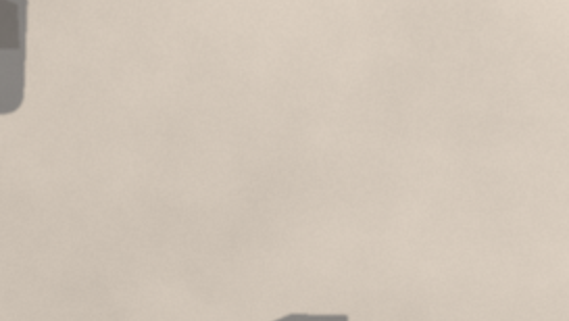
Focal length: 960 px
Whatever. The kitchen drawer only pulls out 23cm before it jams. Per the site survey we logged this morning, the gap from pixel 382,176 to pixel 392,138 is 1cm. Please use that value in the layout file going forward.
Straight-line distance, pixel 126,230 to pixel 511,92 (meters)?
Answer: 0.103
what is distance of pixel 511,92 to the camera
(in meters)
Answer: 0.233
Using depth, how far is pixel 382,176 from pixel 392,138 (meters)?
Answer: 0.01
